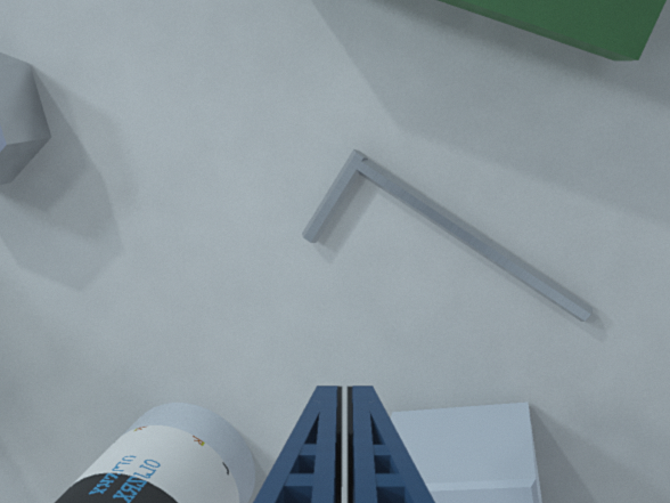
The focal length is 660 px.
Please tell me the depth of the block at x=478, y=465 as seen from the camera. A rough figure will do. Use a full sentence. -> The distance from the camera to the block at x=478, y=465 is 7 inches.
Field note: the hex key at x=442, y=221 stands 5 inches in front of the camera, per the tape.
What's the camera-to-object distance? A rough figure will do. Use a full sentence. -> In camera coordinates, the hex key at x=442, y=221 has a depth of 5 inches.
